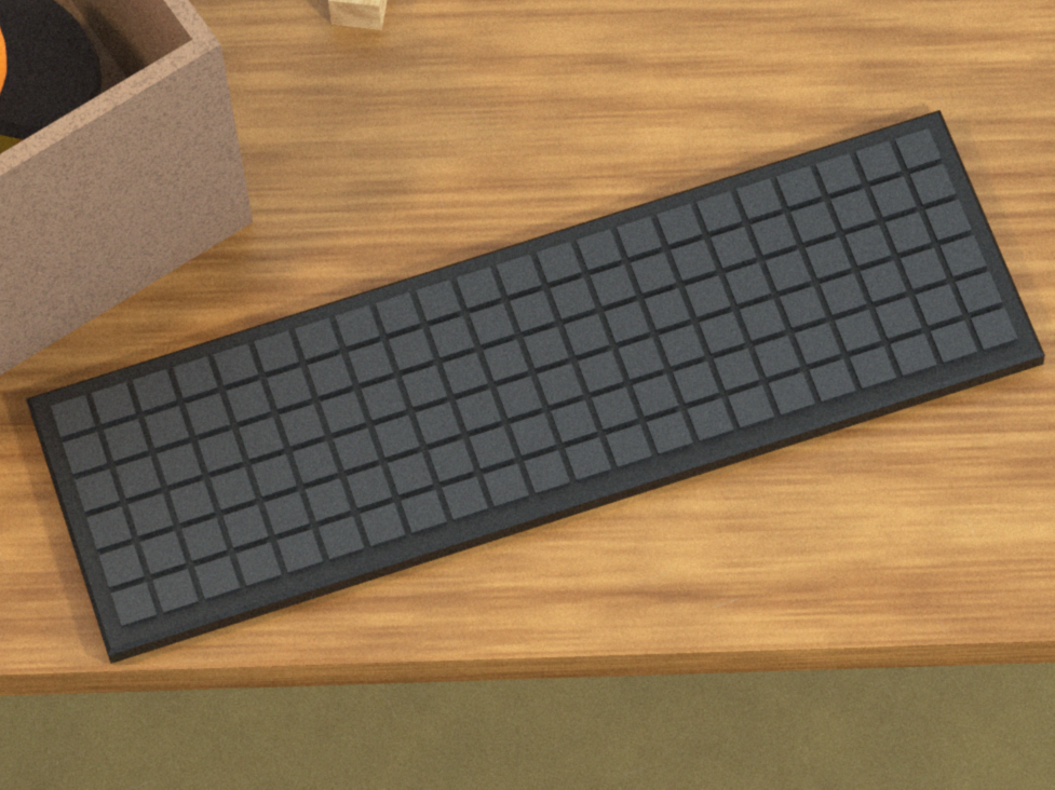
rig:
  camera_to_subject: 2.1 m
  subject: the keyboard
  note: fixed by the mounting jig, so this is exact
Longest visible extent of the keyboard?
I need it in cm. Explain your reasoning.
Depth ≈ 210.0 cm, as given
Edge pixels: (68, 531), (993, 235)
Size in the image = sqrt((993 - 68)^2 + (531 - 235)^2) = 971 px
Focal length ≈ 4700 px
Real size = depth * size in the image / focal length = 210.0 * 971 / 4700 = 43.4 cm
